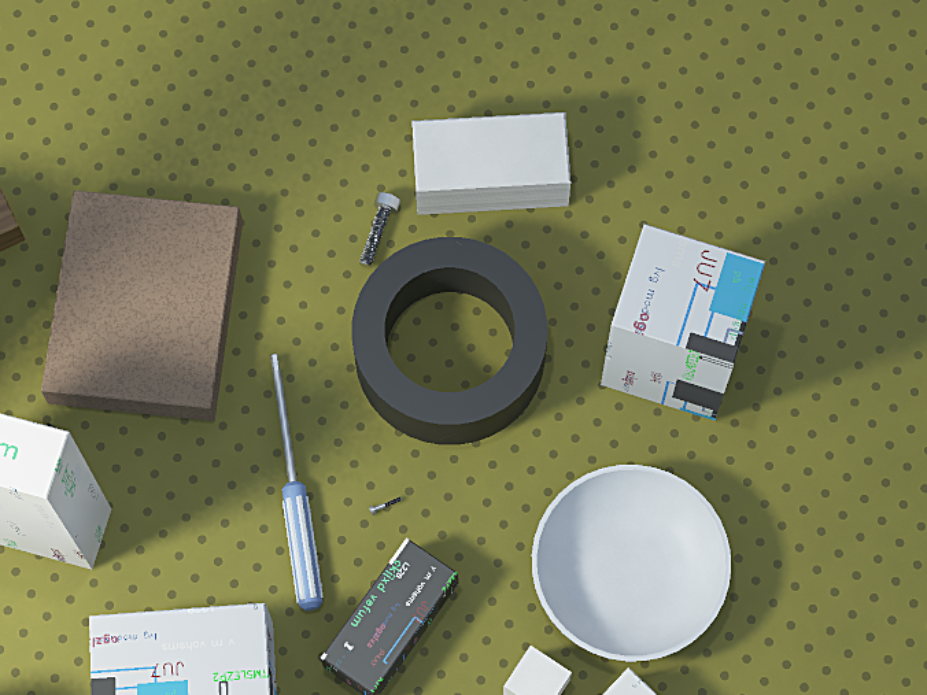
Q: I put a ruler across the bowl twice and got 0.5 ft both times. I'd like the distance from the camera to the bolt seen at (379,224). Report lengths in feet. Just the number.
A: 7.2
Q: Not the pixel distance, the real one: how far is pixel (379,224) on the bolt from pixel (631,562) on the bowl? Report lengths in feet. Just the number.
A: 1.1
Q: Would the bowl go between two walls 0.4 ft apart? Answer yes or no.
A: no
